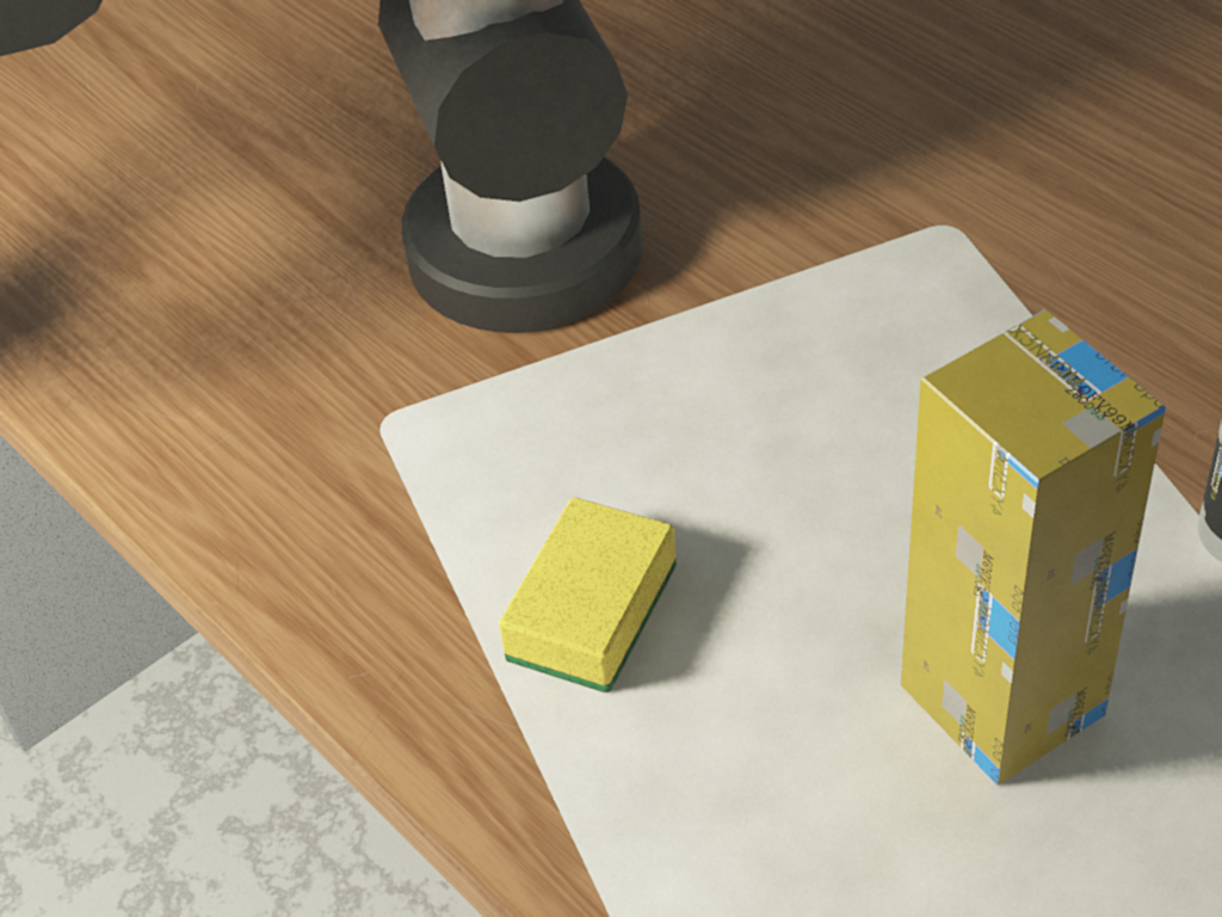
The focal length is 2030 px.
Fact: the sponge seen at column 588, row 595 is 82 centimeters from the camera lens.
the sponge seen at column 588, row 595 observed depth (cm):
82
